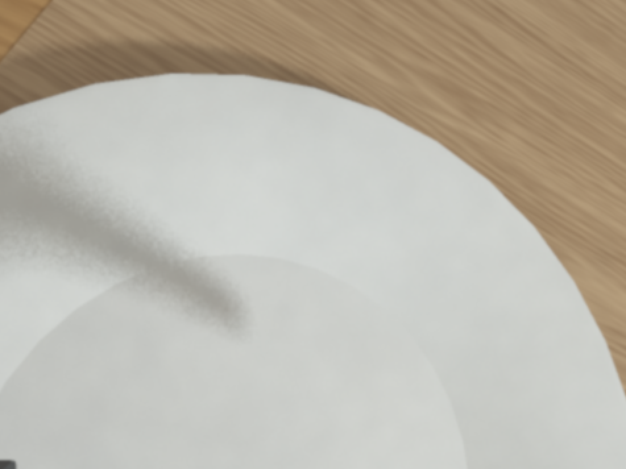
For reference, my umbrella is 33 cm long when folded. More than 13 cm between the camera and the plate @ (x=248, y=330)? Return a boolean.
true
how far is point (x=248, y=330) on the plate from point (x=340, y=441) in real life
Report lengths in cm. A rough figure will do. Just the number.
5
